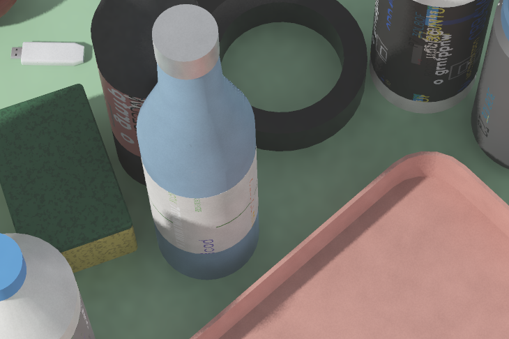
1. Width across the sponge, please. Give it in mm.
About 63 mm.
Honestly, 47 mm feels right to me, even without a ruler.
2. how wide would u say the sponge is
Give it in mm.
About 63 mm.
